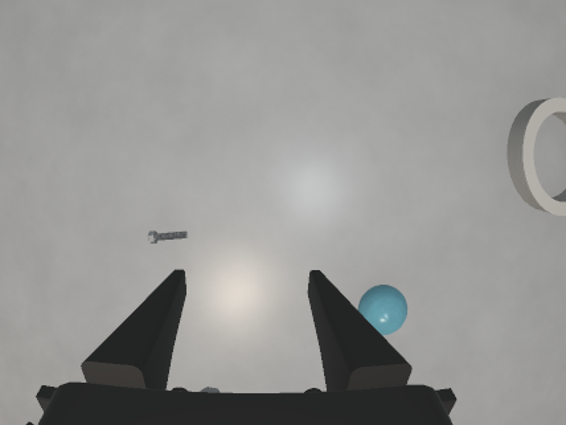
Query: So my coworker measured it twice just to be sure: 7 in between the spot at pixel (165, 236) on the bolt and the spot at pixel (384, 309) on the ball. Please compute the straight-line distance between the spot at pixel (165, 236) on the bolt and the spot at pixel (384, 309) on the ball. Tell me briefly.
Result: Using the given value, 7 in.
